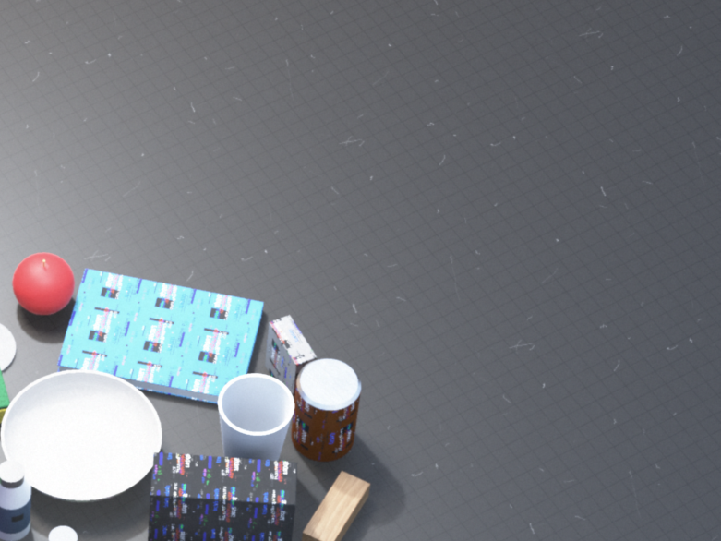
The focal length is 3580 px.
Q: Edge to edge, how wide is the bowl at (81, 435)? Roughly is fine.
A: About 18 cm.
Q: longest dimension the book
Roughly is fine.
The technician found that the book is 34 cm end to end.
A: 34 cm end to end.
